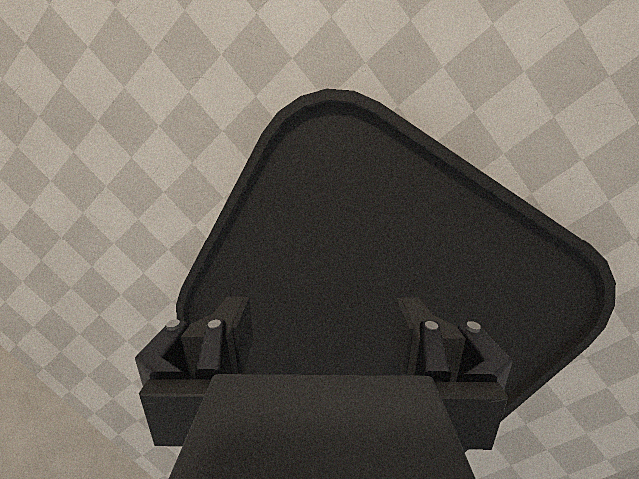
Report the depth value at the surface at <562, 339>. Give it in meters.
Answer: Around 0.207 m.
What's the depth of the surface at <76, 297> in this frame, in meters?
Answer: Around 0.249 m.
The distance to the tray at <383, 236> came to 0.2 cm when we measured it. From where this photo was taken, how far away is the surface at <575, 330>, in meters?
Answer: Around 0.204 m.
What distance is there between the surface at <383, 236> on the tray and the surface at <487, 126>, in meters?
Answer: Around 0.089 m.
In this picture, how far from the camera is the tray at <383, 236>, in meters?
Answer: Roughly 0.2 m. The 0.2 cm figure must have the wrong number or unit.
